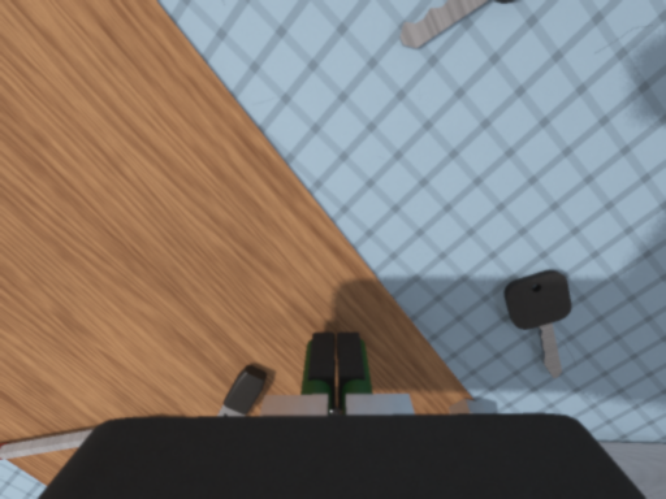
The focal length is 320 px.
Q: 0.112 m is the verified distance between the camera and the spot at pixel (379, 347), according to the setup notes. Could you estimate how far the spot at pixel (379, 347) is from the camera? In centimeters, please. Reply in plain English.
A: The depth is 11.2cm.
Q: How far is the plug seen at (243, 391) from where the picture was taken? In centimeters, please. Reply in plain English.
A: 11.5cm.
